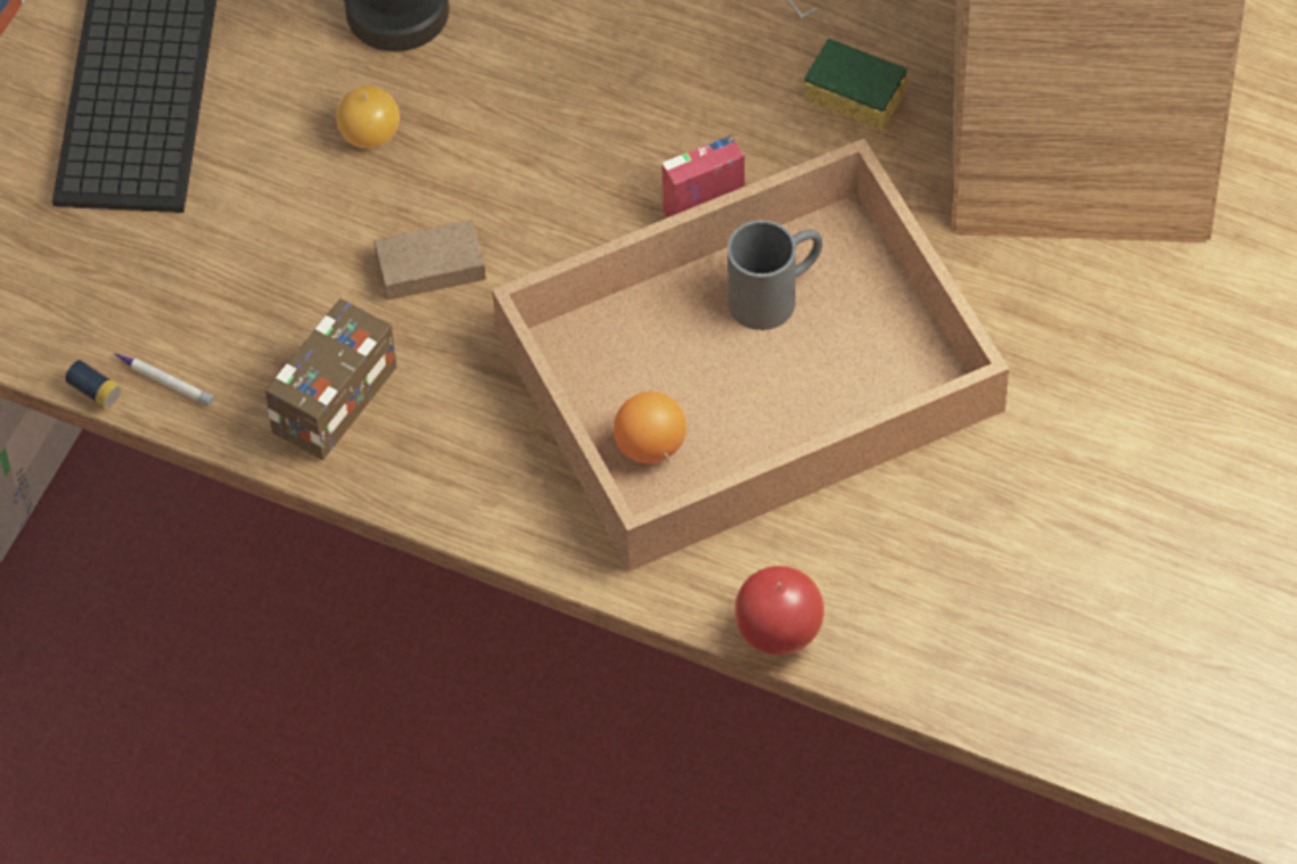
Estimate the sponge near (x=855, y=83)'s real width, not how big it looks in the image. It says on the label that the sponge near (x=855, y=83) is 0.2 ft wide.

Using the given value, 0.2 ft.

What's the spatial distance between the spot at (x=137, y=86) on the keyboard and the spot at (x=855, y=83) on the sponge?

Straight line: 2.2 ft.

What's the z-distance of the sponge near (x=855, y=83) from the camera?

13.8 ft.

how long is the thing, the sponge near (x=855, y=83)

0.3 ft end to end.

